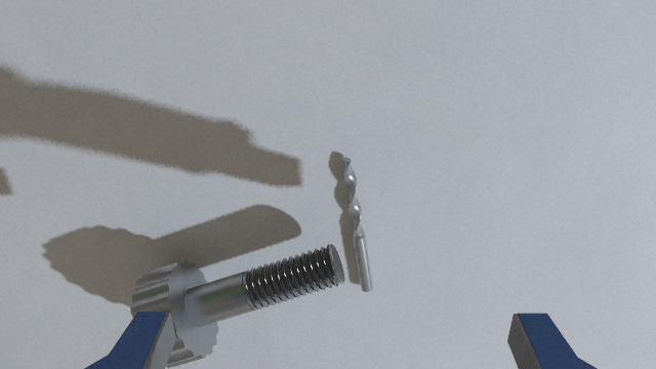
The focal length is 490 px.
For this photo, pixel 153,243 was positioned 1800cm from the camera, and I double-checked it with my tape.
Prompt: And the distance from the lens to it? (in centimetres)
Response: That 1800cm doesn't fit this picture. I'd estimate 20cm.

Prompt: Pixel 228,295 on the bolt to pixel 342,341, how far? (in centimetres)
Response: ~7cm

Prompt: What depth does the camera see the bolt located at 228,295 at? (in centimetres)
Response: ~18.1cm

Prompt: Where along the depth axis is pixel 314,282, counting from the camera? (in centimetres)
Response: ~17.8cm

